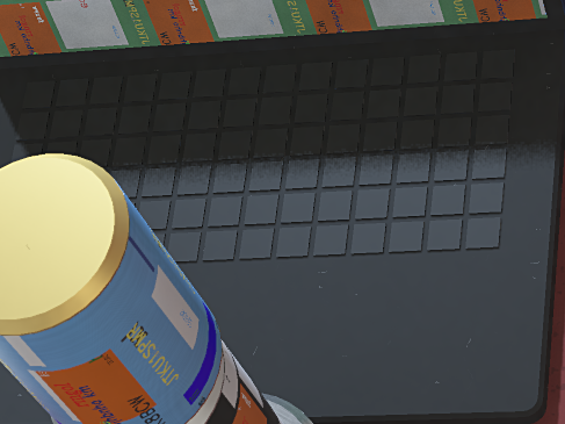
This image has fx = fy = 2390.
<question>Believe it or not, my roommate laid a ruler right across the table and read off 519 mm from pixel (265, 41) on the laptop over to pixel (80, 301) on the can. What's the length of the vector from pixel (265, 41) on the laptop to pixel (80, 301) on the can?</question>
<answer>It comes to 519 mm.</answer>
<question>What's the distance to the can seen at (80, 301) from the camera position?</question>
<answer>It's 1107 mm away.</answer>
